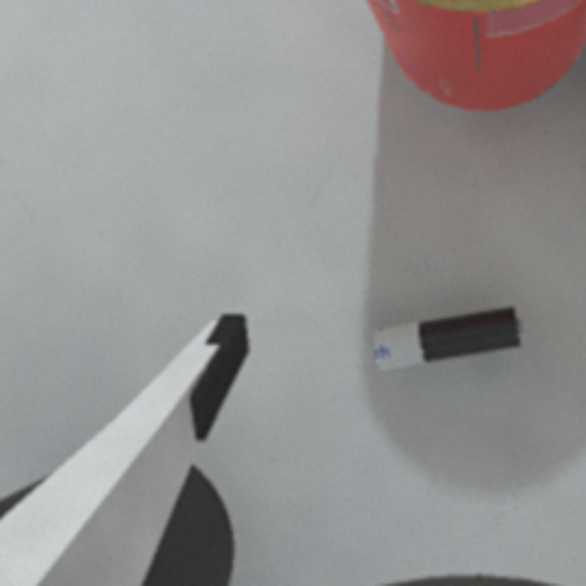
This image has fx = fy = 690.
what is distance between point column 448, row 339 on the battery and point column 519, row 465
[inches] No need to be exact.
About 2 inches apart.
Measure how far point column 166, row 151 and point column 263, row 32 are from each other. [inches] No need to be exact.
roughly 2 inches
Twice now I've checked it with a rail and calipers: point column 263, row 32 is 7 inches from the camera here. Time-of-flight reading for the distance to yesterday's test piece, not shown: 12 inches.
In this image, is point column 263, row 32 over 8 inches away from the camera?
no
